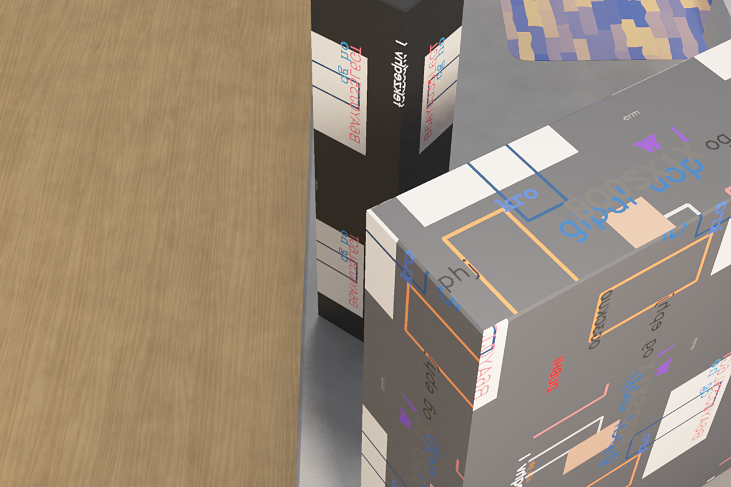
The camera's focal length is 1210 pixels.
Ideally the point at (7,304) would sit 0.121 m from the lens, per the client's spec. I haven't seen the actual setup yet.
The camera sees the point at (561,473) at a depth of 0.431 m.
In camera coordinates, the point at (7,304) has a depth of 1.829 m.
